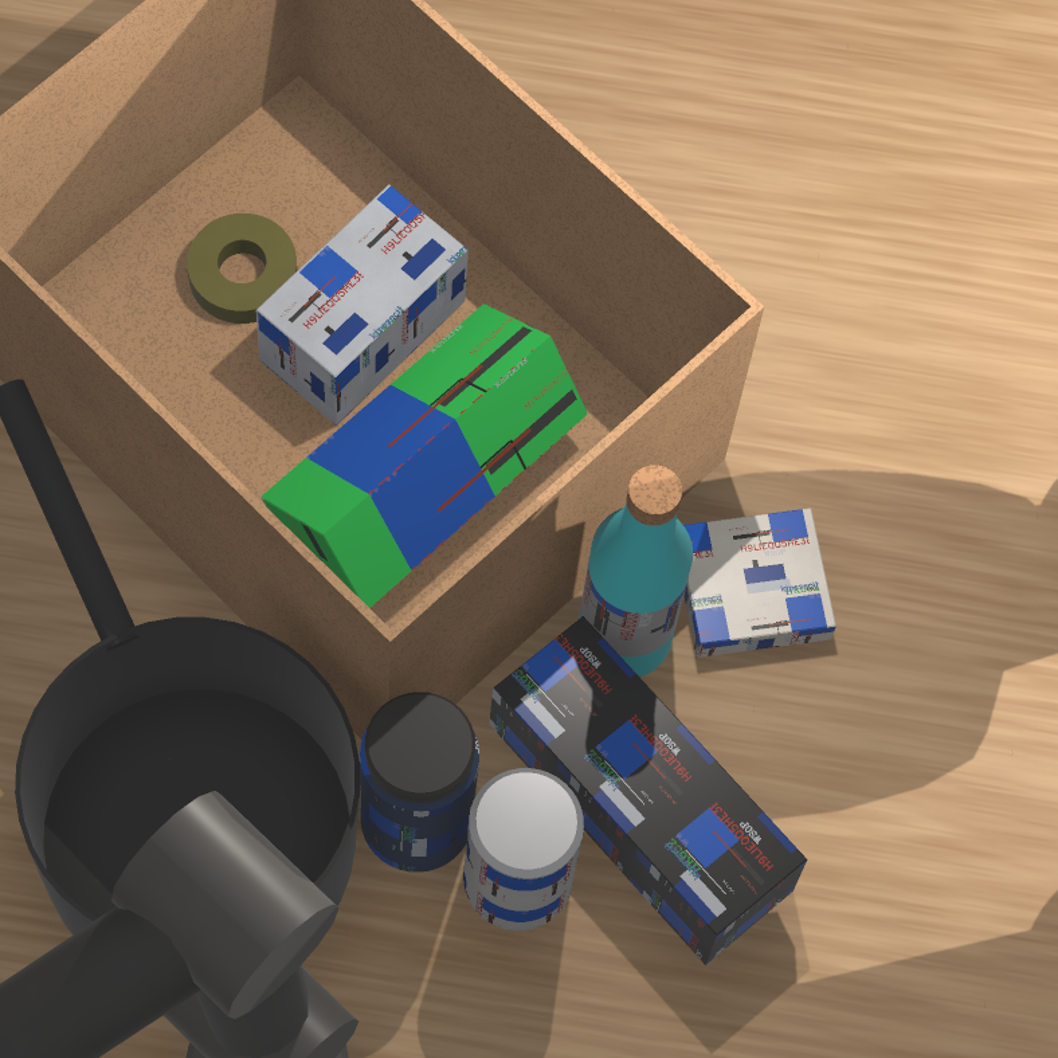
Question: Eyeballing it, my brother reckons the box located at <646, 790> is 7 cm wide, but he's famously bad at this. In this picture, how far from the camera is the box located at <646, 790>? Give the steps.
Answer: True size ≈ 8.7 cm
Edges: (591, 836), (697, 741)
Size in the image = √((697 − 591)² + (836 − 741)²) = 142 px
Focal length ≈ 3160 px
Distance from the camera = focal length × true size / size in the image = 3160 × 8.7 / 142 = 193.6 cm
